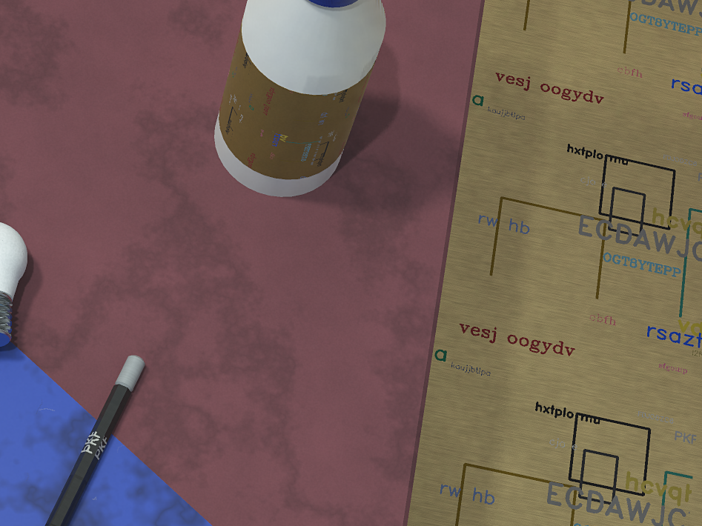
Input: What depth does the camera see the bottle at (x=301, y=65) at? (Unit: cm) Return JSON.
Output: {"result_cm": 86.1}
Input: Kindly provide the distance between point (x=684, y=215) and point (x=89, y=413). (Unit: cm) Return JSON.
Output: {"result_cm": 104.9}
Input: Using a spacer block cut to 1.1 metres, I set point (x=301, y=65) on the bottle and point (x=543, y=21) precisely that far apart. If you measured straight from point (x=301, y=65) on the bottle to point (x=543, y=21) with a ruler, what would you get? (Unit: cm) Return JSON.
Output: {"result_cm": 110}
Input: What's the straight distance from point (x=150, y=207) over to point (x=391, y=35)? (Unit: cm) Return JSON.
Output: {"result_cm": 13.7}
